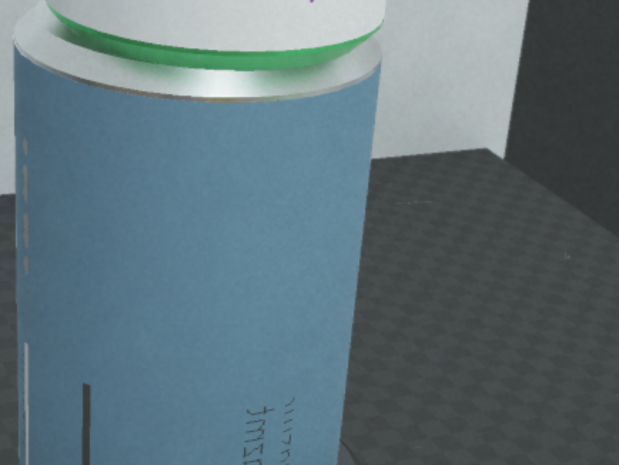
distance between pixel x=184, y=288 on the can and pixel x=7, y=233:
35 cm
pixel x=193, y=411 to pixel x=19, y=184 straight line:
5.8 cm
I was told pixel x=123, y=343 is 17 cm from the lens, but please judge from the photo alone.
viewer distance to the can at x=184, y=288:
25.6 cm
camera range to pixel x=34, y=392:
28.3 cm
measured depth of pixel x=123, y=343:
26.3 cm
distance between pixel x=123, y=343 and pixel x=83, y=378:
1.4 cm
